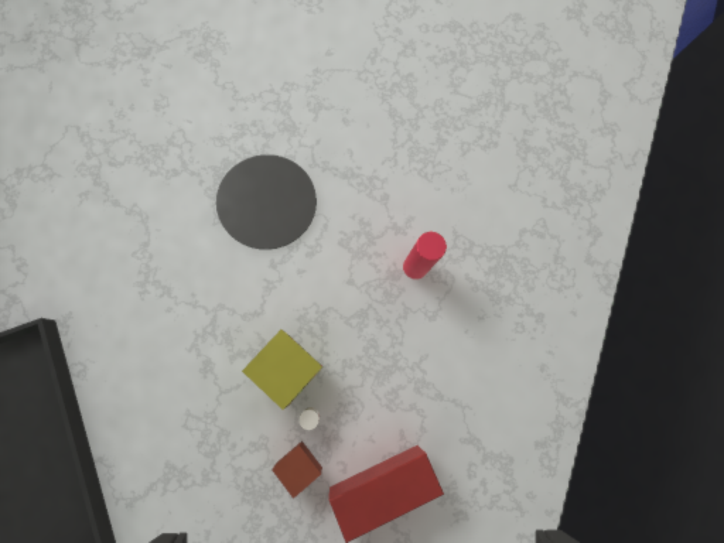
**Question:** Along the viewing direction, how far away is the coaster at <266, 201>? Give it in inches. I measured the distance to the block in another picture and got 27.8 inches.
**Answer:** About 17.8 inches from the camera.

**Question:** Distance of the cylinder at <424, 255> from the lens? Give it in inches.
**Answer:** I'd say 14.6 inches.

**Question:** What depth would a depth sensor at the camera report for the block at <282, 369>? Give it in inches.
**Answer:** I'd estimate 14.9 inches.

